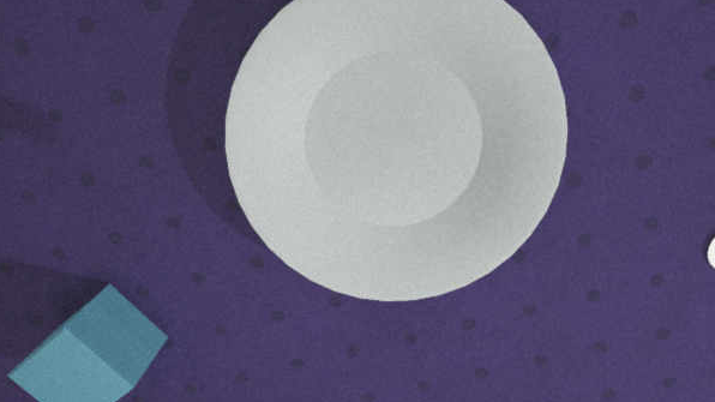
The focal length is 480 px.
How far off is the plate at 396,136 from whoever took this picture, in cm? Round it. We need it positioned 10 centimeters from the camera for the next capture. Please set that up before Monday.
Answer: Approx. 23 centimeters
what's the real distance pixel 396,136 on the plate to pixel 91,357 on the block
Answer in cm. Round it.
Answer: Approx. 18 centimeters
